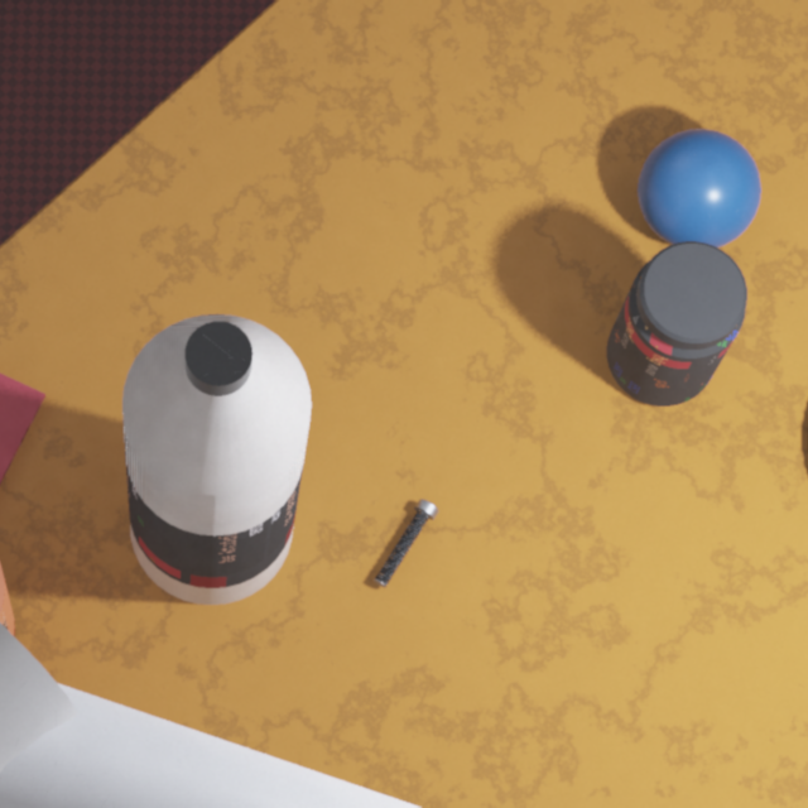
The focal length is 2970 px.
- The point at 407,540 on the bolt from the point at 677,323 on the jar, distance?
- In the real scene, the point at 407,540 on the bolt and the point at 677,323 on the jar are separated by 0.19 m, point to point.
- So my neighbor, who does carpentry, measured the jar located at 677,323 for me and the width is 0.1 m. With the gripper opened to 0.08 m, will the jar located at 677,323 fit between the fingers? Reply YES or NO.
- NO
